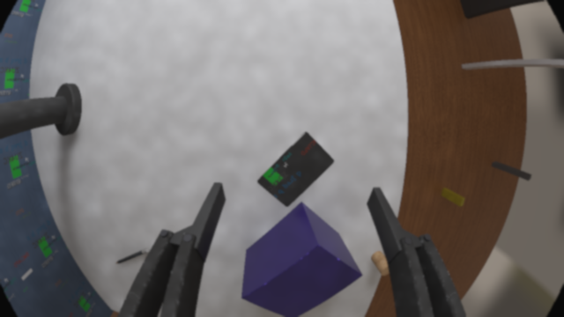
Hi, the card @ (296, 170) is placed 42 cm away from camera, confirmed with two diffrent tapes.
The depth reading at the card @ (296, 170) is 42 cm.
